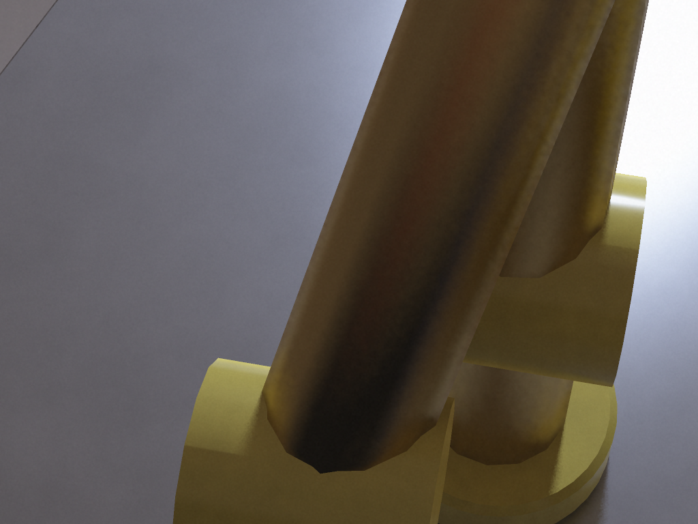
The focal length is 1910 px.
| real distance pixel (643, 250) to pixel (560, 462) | 16 centimetres |
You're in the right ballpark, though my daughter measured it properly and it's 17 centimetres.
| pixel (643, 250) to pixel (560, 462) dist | 17 centimetres |
